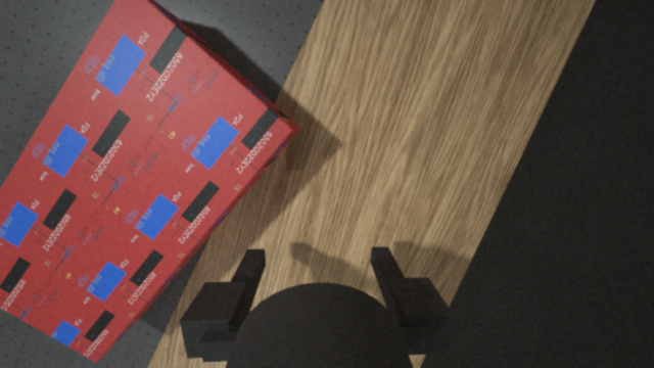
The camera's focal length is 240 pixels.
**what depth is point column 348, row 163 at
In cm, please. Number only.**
19.8

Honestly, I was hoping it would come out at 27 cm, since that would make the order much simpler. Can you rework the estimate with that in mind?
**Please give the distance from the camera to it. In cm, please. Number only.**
19.8

